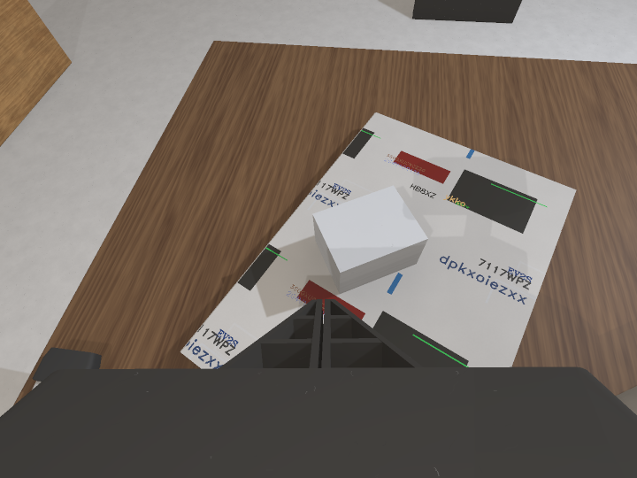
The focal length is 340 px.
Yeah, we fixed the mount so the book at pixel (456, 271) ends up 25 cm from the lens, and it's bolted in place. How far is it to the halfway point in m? 0.125 m.
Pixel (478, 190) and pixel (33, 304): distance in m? 1.812 m.
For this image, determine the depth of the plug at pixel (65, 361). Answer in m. 0.236 m.
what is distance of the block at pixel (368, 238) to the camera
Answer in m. 0.223 m.
